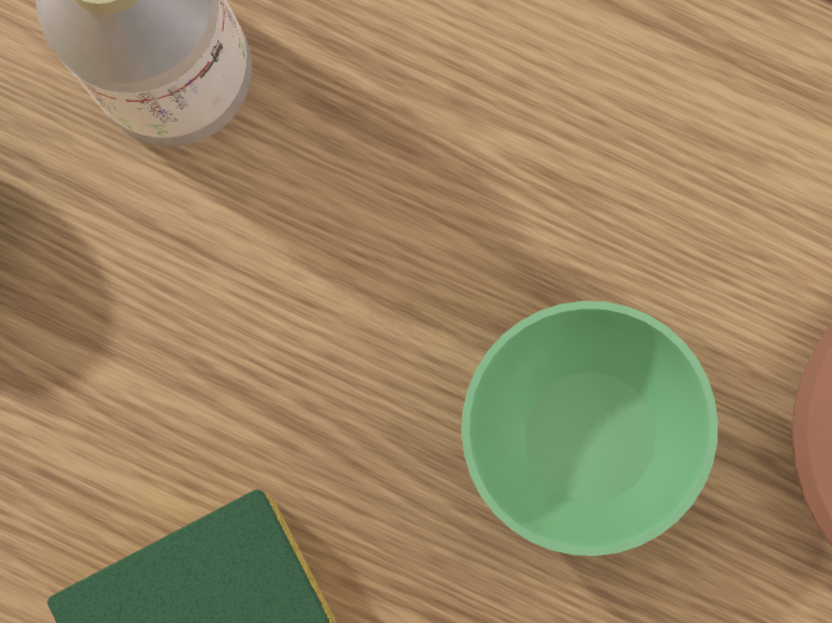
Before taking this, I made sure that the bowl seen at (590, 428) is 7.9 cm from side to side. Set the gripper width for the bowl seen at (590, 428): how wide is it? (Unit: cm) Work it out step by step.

True size ≈ 7.9 cm, as given
There's nothing to calculate: the width is 7.9 cm.
